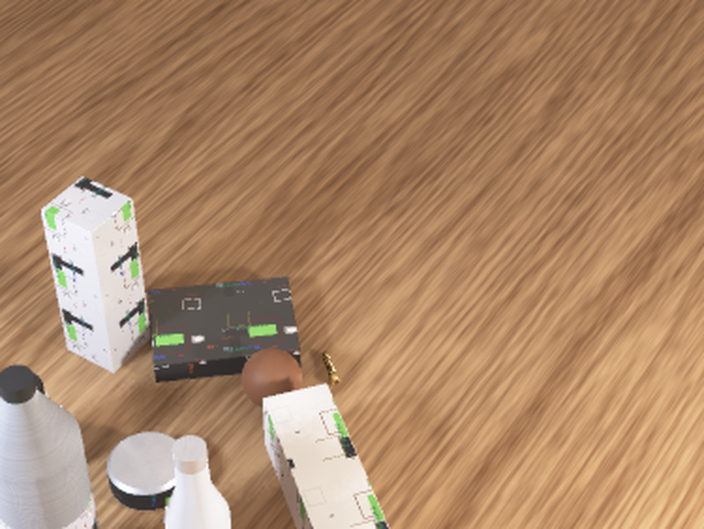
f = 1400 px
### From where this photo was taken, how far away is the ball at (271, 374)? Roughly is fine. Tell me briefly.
About 1.5m from the camera.

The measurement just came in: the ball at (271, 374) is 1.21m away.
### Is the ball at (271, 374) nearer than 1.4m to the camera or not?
Yes.

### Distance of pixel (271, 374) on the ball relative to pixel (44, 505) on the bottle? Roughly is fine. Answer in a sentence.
It comes to 0.29m.

